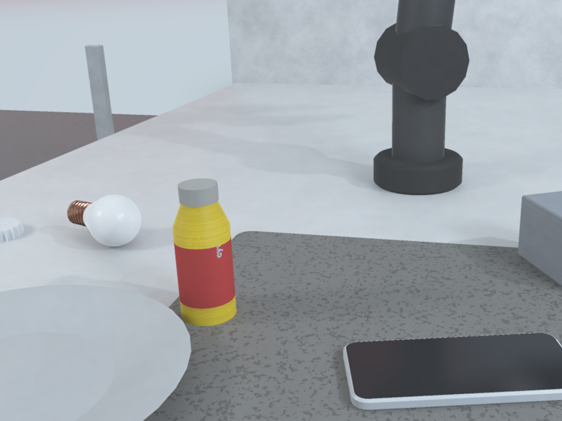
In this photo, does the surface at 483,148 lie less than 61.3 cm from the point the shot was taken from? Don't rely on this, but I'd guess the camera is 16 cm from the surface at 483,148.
Nope
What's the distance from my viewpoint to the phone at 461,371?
45.5 cm
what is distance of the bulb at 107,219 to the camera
68.7 cm
